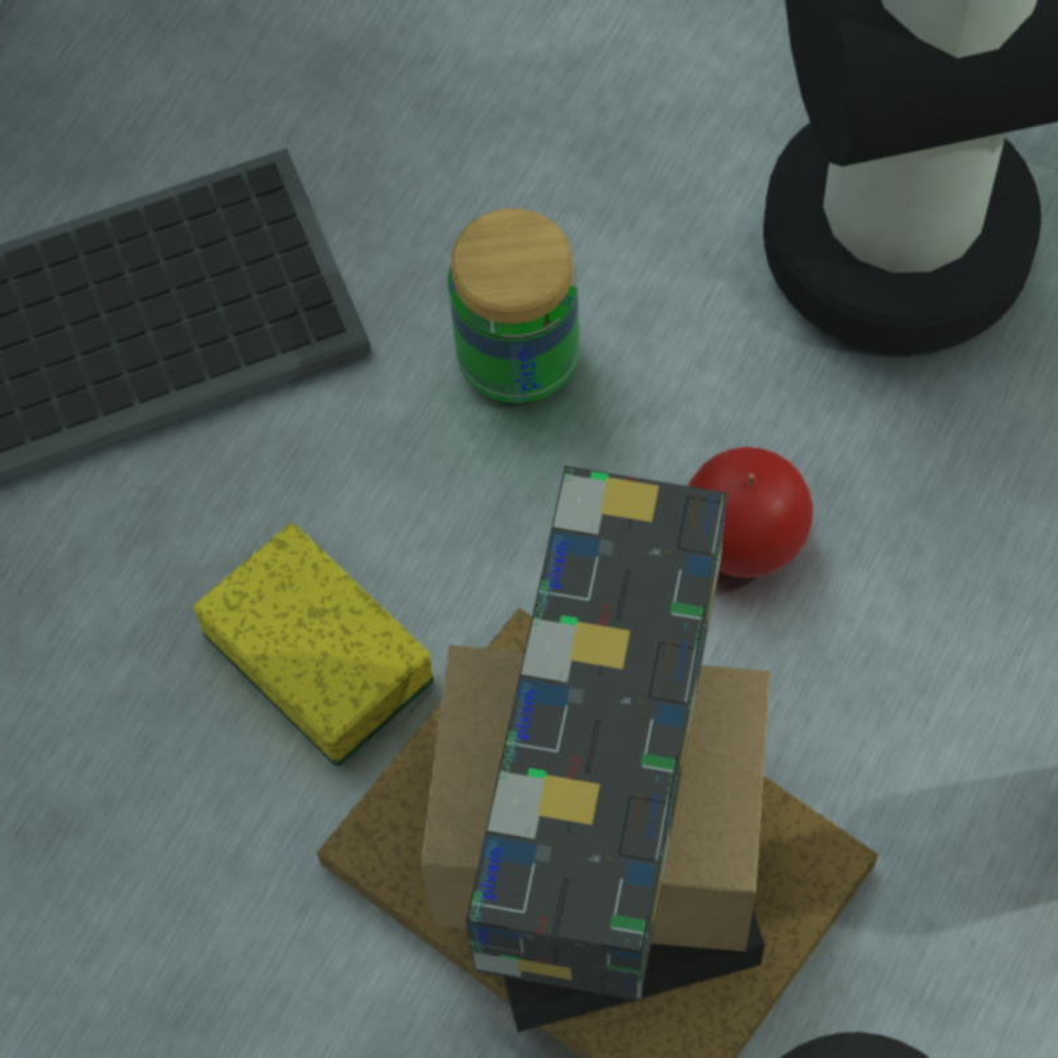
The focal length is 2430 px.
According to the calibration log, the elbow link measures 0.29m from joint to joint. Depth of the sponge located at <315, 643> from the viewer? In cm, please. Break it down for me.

Physical span ~ 10.5 cm
Edge pixels: (239, 566), (391, 719)
Span in the image = sqrt((391 - 239)**2 + (719 - 566)**2) = 216 px
Depth = focal length * physical span / span in the image = 2430 * 10.5 / 216 = 118.1 cm
